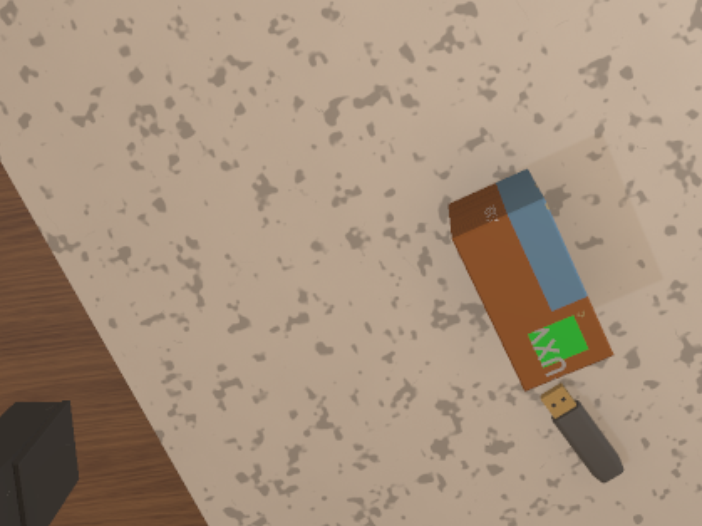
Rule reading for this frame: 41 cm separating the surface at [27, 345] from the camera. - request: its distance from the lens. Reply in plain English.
41 cm.

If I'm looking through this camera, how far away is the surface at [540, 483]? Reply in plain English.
40.7 cm from the camera.

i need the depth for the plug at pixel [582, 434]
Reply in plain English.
It's 38.7 cm away.

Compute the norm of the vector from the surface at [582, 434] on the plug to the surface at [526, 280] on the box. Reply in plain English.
It comes to 10.6 cm.

